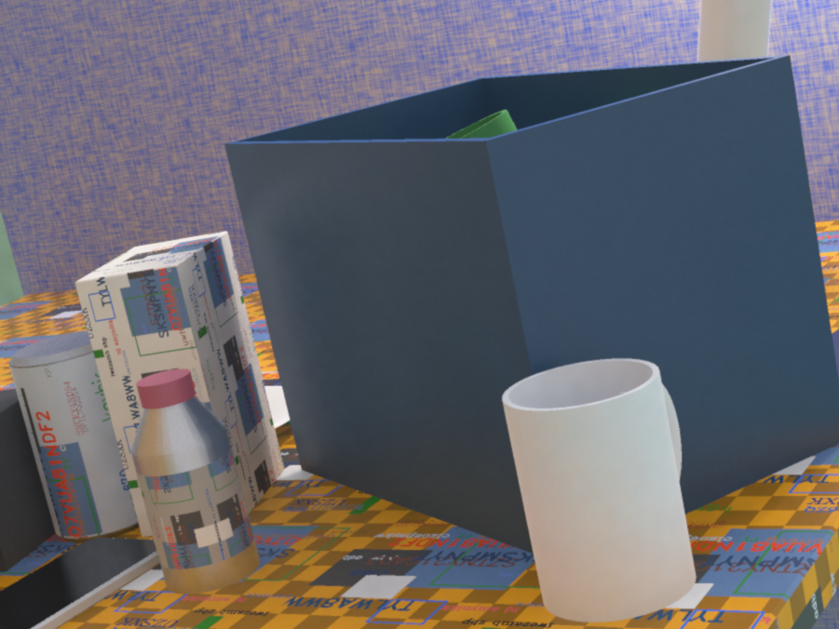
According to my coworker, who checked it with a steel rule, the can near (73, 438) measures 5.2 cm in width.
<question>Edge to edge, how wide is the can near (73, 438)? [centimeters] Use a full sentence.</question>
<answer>The span of the can near (73, 438) from edge to edge is 5.2 cm.</answer>
